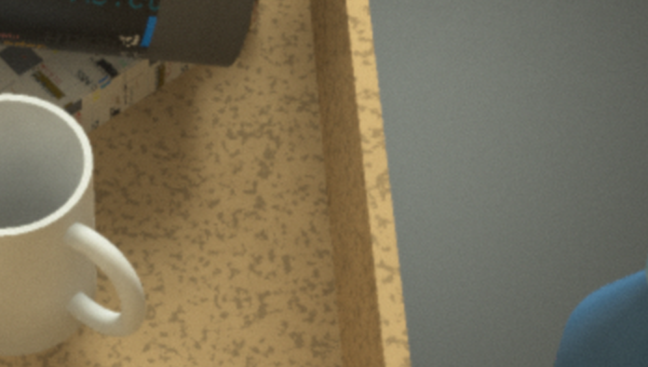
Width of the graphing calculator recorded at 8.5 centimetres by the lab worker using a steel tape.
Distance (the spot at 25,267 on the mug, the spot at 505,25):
29.6 centimetres
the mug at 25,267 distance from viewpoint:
77.4 centimetres
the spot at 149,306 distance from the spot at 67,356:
4.3 centimetres
